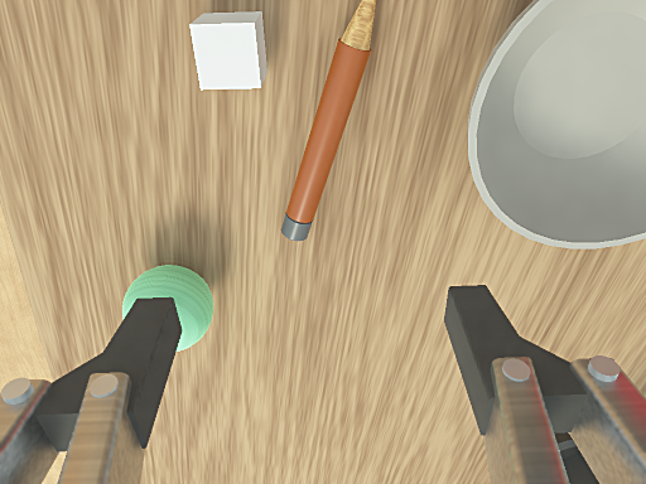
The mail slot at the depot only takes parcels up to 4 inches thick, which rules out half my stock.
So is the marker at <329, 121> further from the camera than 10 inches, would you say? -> Nope
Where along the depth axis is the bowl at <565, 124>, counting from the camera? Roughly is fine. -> Approx. 8 inches
